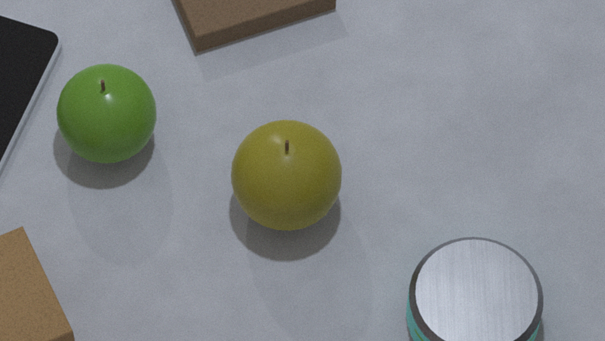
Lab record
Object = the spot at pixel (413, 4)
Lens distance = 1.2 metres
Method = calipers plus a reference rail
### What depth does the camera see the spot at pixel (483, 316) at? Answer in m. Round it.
The range from the camera to the spot at pixel (483, 316) is 1.1 metres.

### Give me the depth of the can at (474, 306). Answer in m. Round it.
The can at (474, 306) has a depth from the camera of 1.1 metres.

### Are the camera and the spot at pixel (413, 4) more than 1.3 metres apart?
nope

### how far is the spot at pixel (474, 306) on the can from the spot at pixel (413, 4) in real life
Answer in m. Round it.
In the real scene, the spot at pixel (474, 306) on the can and the spot at pixel (413, 4) are separated by 0.2 metres, point to point.

